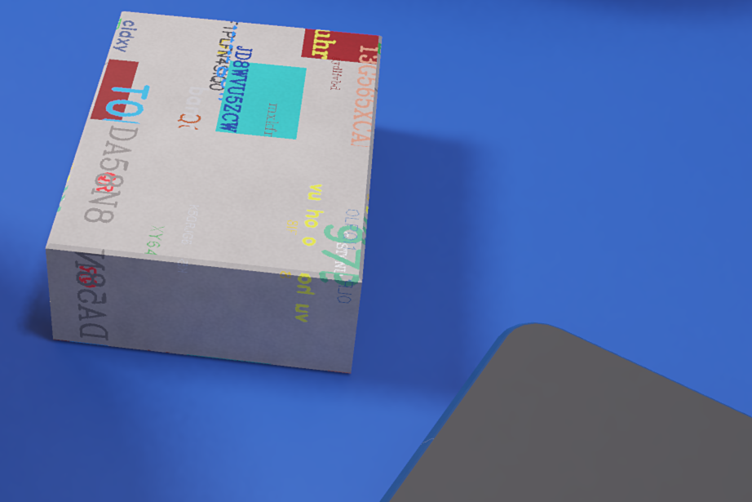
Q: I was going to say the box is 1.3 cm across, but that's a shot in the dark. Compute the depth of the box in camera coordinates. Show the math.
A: Physical size ≈ 6.4 cm
Edge pixels: (69, 176), (367, 204)
Size in the image = √((367 - 69)² + (204 - 176)²) = 299 px
Focal length ≈ 1420 px
Distance = focal length · physical size / size in the image = 1420 · 6.4 / 299 = 30.4 cm
